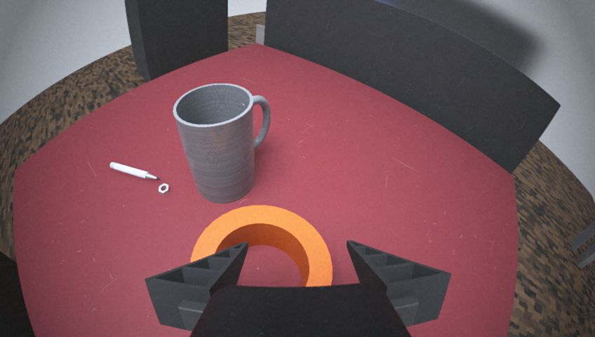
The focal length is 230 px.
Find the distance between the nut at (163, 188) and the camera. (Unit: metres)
0.251m
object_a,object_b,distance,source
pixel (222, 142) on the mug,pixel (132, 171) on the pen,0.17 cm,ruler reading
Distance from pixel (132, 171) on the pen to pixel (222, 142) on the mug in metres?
I think there's been a mix-up: it looks like 0.171m, not 0.17 cm.
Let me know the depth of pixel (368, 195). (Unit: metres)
0.284m
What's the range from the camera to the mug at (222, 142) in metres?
0.189m
